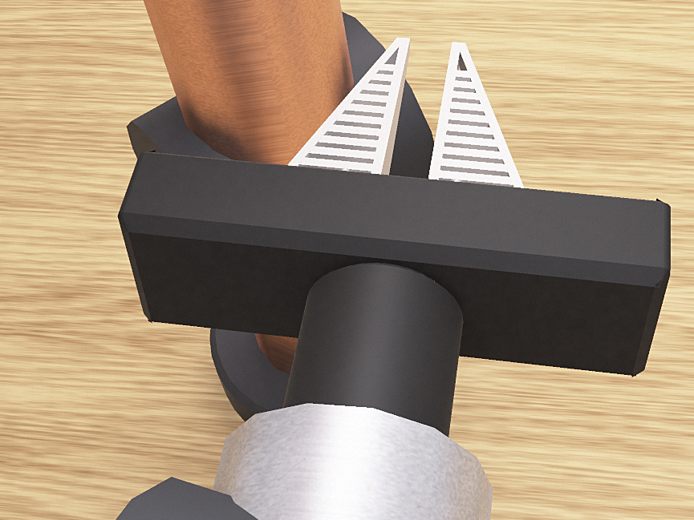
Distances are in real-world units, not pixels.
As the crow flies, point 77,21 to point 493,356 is 600 mm.
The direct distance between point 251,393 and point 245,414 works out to 18 mm.
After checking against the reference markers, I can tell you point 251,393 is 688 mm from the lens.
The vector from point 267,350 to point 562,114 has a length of 263 mm.
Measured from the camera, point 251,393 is 688 mm away.
